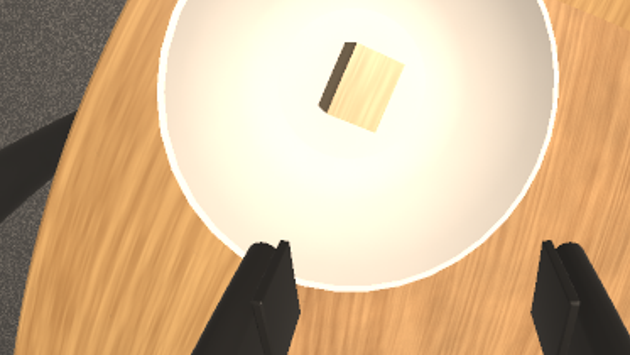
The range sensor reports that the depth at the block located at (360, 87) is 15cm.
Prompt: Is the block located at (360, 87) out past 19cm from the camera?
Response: No

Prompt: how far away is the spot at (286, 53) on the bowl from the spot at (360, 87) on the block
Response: 3cm

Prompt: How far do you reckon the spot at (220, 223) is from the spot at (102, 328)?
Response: 9cm

